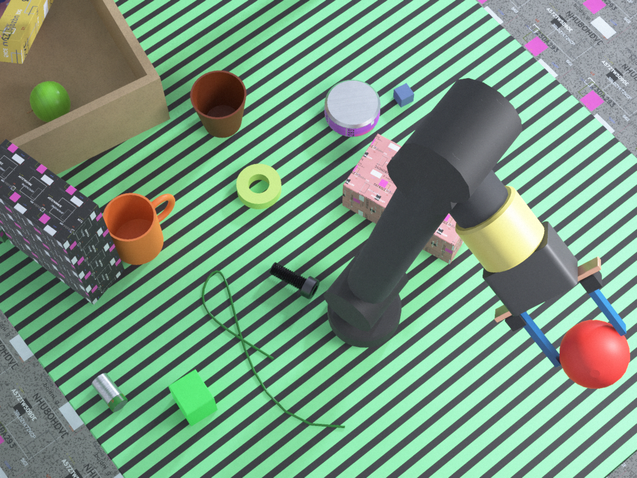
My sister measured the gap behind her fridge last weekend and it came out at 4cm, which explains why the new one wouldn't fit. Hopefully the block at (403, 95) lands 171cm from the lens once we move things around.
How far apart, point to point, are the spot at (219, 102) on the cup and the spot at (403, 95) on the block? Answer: Approximately 28cm.
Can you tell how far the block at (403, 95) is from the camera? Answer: 182cm or so.
